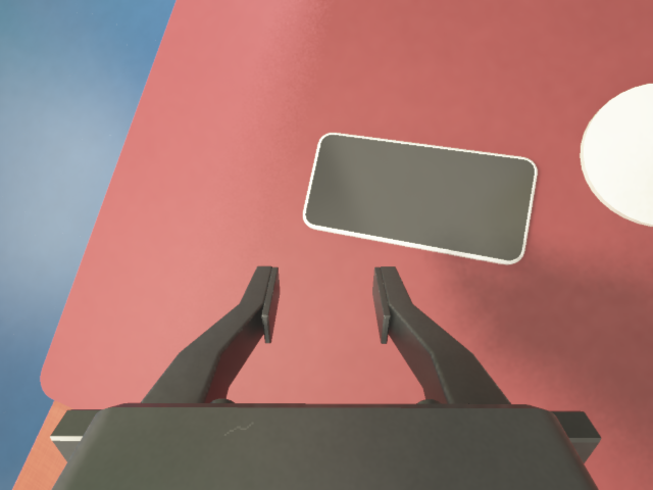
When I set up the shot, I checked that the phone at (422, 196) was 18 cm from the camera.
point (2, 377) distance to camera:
86.2 cm
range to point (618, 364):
16.2 cm
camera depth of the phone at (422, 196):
18 cm
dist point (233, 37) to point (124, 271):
15.5 cm
